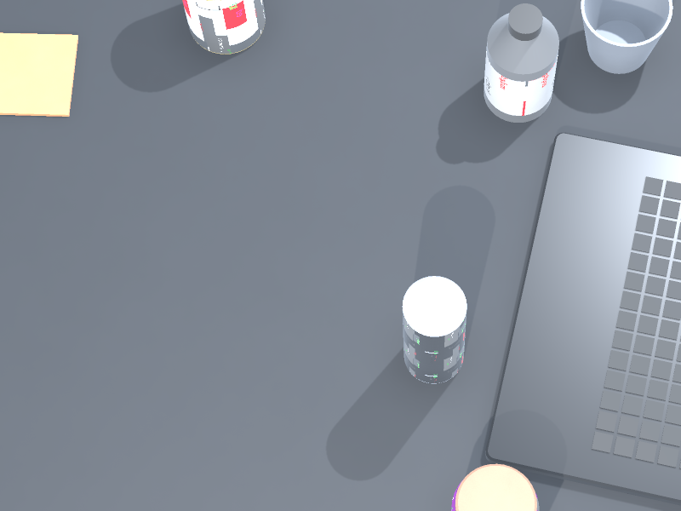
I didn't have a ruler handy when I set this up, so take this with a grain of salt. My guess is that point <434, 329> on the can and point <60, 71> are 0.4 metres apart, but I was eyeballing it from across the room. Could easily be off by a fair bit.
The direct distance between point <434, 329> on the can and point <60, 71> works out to 0.5 metres.
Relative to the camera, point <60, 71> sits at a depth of 1.7 metres.
